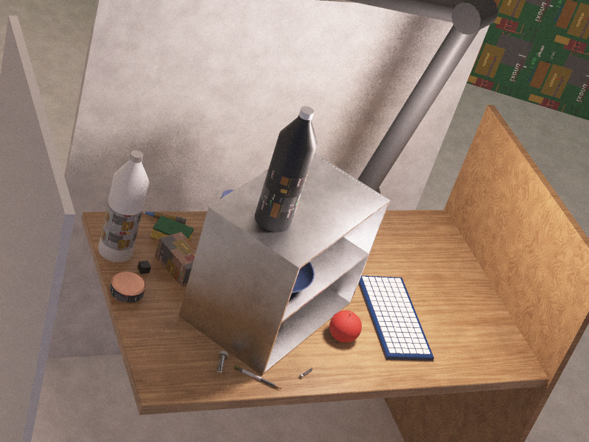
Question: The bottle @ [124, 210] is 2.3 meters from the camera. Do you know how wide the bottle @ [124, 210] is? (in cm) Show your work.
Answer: Depth ≈ 230.0 cm (from the question)
Opposite edges: (108, 202), (142, 209)
Size in pixels = √((142 - 108)² + (209 - 202)²) = 35 px
Focal length ≈ 1290 px
True size = depth × size in pixels / focal length = 230.0 × 35 / 1290 = 6.2 cm
